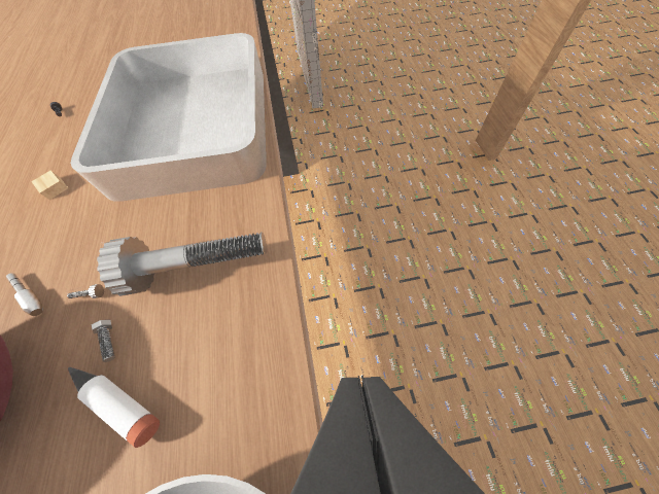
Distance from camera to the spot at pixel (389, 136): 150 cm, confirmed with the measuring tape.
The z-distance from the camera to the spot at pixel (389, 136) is 150 cm.
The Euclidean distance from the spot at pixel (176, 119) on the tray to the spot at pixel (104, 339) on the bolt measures 26 cm.
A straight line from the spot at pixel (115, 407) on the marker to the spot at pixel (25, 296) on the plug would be 14 cm long.
